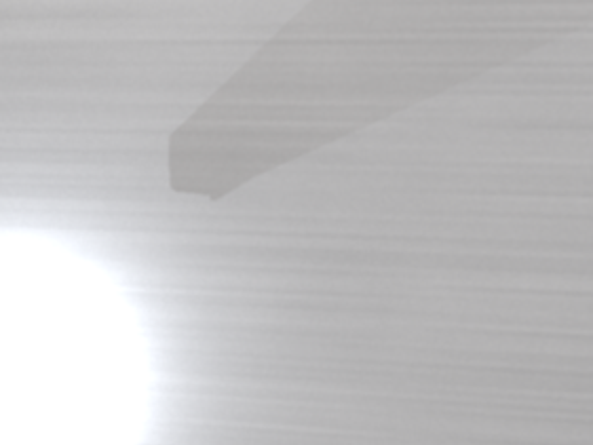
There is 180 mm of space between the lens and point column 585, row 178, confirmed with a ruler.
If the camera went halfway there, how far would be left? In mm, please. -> 90 mm
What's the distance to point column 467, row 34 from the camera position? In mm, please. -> about 178 mm
